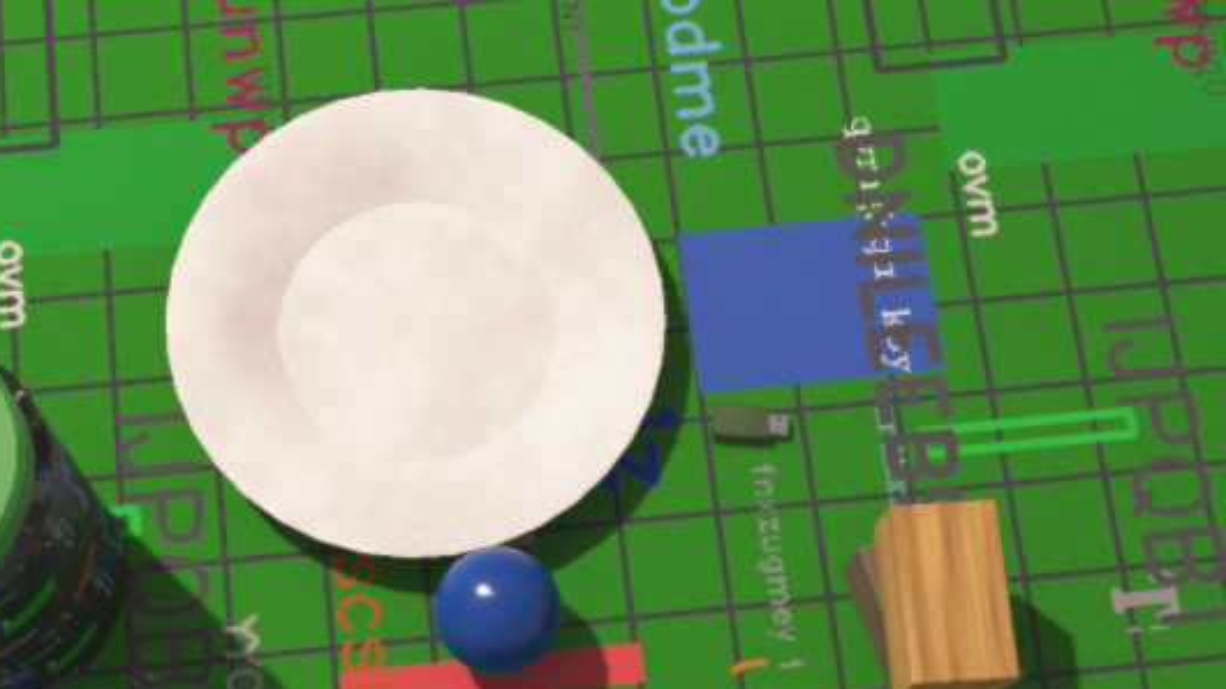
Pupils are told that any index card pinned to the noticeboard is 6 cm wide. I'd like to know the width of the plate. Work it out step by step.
Depth ≈ 65.7 cm
Edges: (167, 323), (662, 323)
Span in pixels = 662 − 167 = 495 px
Focal length ≈ 1880 px
Real span = depth × span in pixels ÷ focal length = 65.7 × 495 ÷ 1880 = 17.3 cm
